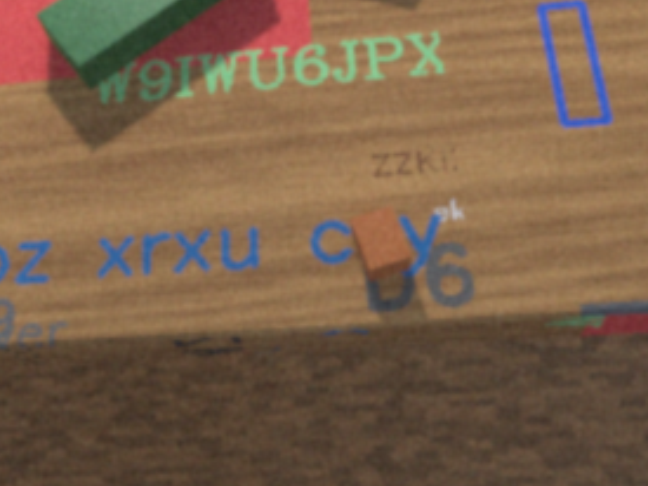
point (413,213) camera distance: 402 mm
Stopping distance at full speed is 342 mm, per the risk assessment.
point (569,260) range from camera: 391 mm
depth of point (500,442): 1234 mm
